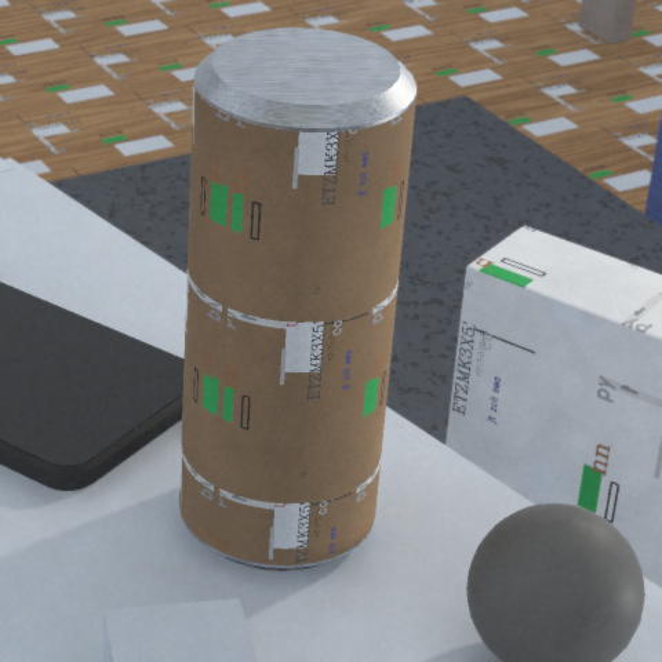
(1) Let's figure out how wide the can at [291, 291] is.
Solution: 52 millimeters
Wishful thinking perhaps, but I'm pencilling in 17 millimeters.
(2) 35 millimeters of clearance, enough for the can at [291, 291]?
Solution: nope
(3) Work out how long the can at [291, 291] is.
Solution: 140 millimeters
